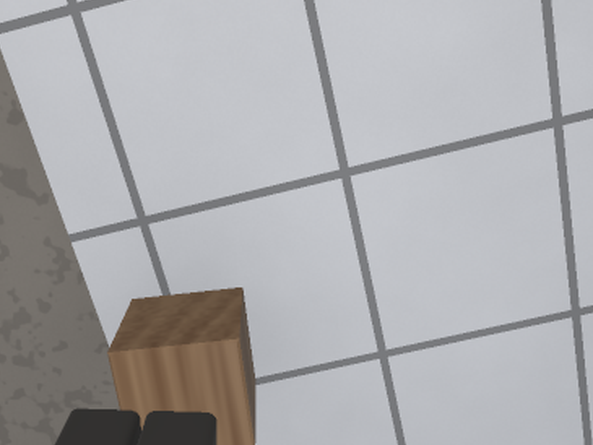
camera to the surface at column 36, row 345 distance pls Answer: Its depth is about 19.1 cm.
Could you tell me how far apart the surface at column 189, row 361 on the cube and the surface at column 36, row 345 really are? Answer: I'd say 6.5 cm.
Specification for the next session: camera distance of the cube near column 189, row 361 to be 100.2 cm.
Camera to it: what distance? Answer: The camera is 15.5 cm from the cube near column 189, row 361.
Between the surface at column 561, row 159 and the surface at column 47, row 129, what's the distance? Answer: The distance is about 14.1 cm.
